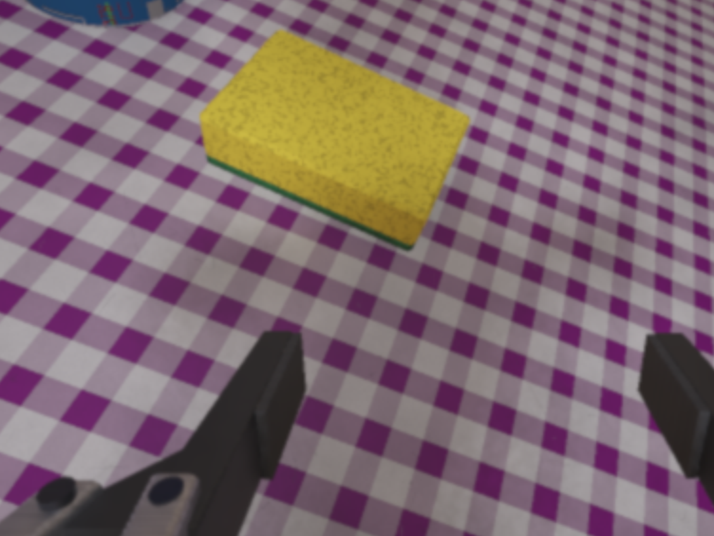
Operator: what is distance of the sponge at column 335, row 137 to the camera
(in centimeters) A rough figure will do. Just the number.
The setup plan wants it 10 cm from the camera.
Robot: 23
